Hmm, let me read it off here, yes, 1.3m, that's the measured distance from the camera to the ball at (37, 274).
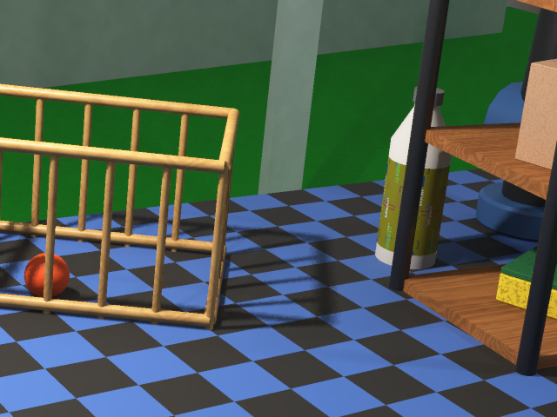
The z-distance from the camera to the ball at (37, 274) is 1.3m.
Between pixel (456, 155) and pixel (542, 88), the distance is 0.125m.
